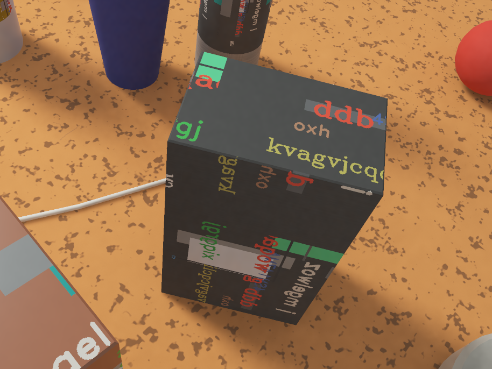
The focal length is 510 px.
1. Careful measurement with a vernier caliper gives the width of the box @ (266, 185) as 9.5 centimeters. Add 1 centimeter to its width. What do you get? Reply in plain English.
That comes to 10.5 centimeters.
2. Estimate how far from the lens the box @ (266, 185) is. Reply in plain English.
23.2 centimeters.
